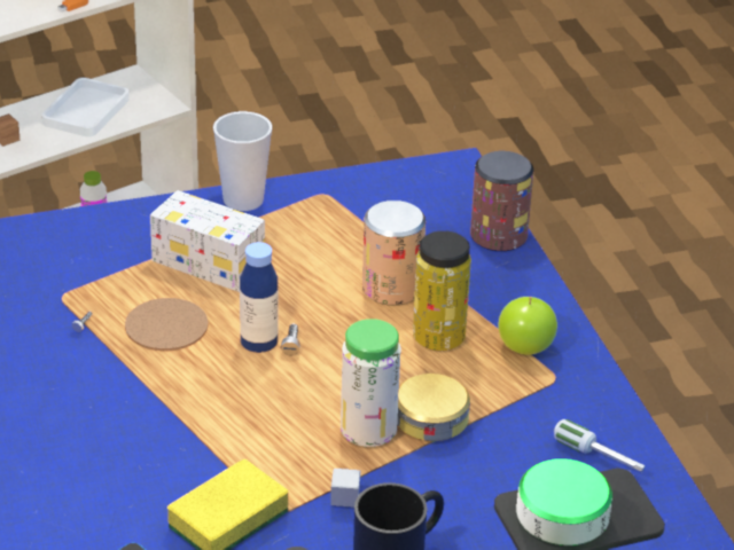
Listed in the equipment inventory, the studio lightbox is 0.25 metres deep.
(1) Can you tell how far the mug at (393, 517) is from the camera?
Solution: around 2.1 metres
